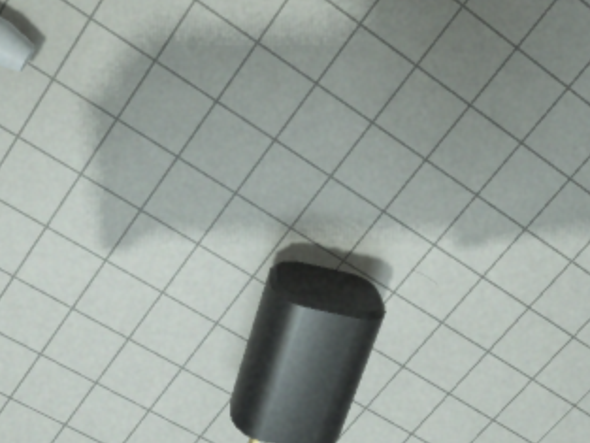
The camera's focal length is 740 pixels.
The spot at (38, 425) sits 22.2 centimetres from the camera.
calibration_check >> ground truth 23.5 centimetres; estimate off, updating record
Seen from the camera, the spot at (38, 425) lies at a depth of 23.5 centimetres.
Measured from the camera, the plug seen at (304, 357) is 20.2 centimetres away.
